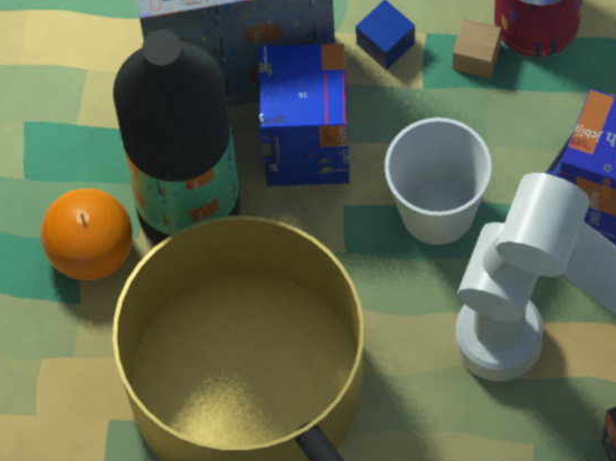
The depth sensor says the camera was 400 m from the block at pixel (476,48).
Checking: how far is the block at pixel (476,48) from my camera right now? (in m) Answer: I think there's been a mix-up: it looks like 2.86 m, not 400 m.
